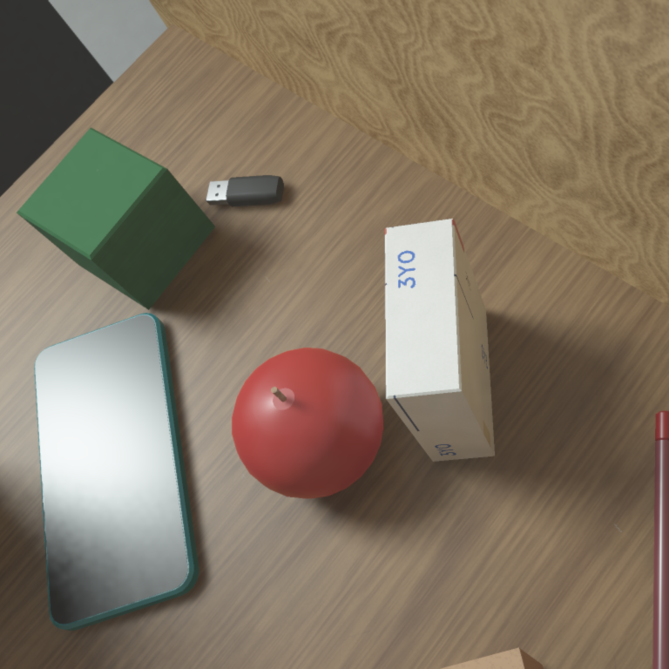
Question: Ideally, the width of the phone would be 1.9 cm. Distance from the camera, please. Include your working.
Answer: Physical span ≈ 7.0 cm
Endpoints: (41, 481), (183, 461)
Apparent span = √((183 − 41)² + (481 − 461)²) = 143 px
Focal length ≈ 870 px
Depth = focal length × physical span / apparent span = 870 × 7.0 / 143 = 42.6 cm
